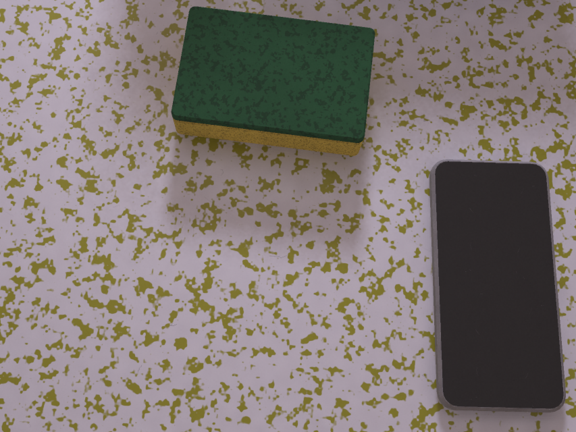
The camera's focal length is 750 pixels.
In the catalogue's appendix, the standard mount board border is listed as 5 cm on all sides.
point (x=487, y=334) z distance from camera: 42 cm
